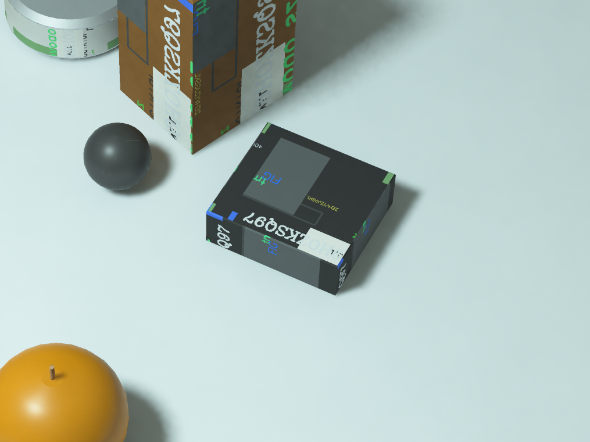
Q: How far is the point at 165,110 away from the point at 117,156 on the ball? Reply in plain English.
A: The vector from the point at 117,156 on the ball to the point at 165,110 has a length of 0.058 m.
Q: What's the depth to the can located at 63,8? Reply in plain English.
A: Along the camera's viewing axis, the can located at 63,8 is 1.353 m out.
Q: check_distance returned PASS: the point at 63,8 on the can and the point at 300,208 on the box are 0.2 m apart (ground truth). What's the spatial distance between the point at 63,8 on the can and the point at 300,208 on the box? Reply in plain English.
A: The segment joining the point at 63,8 on the can and the point at 300,208 on the box has a length of 0.2 m.
